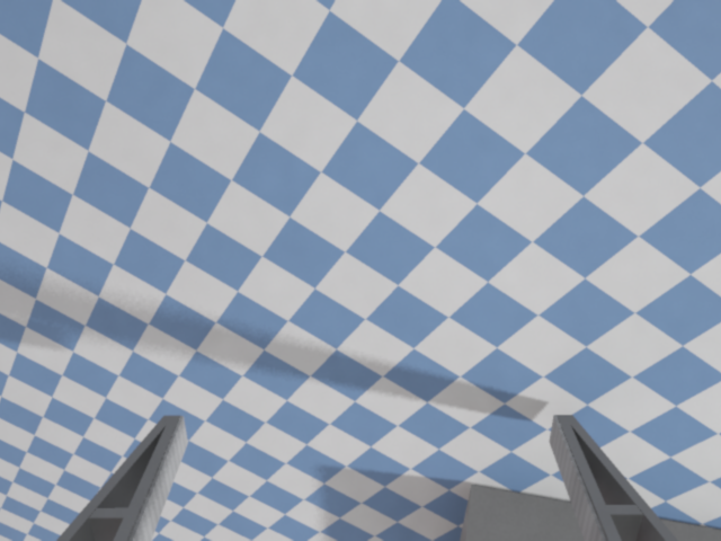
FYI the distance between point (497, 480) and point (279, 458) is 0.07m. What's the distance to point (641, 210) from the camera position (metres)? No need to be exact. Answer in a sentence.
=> The camera is 0.12m from point (641, 210).
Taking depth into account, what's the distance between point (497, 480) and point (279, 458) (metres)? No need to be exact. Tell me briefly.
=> Based on your figure, 0.07m.
